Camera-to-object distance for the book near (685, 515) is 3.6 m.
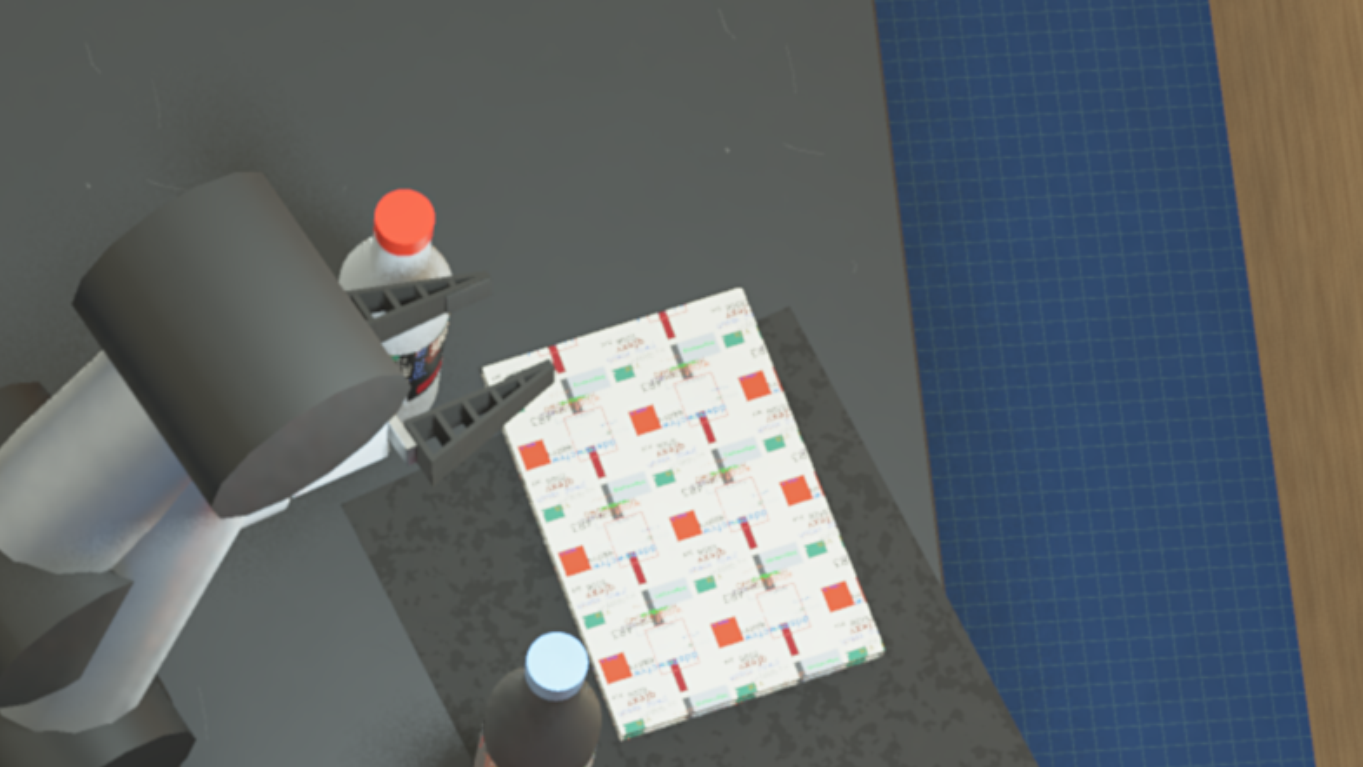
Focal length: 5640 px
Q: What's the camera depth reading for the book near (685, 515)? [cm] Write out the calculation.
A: Distance from the camera = 360.0 cm (as stated)
Answer: 360.0 cm
